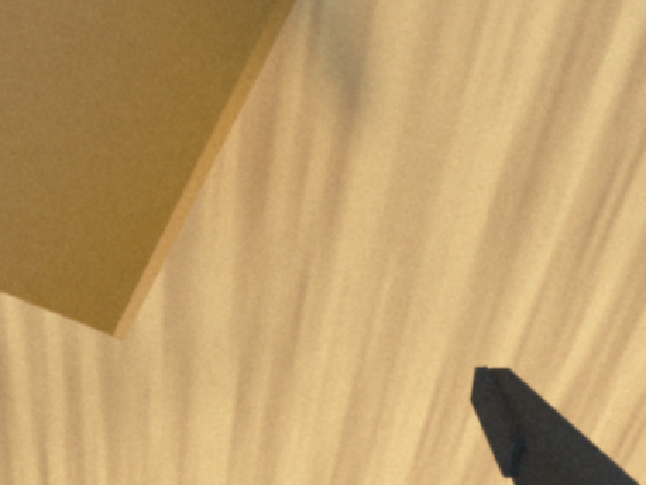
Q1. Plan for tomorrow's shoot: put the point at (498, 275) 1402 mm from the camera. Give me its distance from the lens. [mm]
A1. 113

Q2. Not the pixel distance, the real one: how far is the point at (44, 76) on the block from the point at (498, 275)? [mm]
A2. 91

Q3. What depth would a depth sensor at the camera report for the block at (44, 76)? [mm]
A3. 48

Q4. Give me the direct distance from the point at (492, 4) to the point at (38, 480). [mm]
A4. 140

